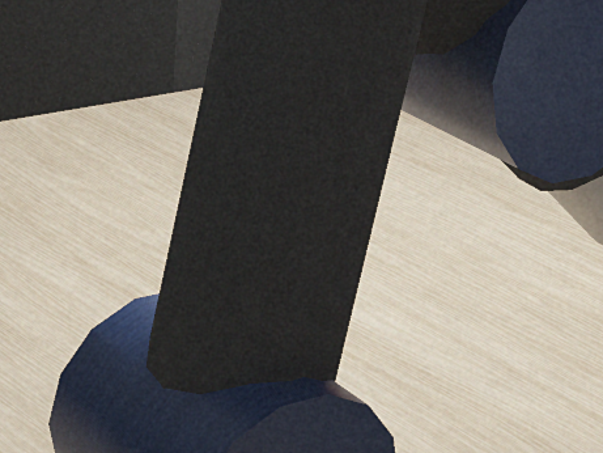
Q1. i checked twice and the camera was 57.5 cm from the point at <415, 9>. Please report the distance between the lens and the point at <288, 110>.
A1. The range from the camera to the point at <288, 110> is 56.8 cm.

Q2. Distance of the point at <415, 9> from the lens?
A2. The distance from the camera to the point at <415, 9> is 57.5 cm.

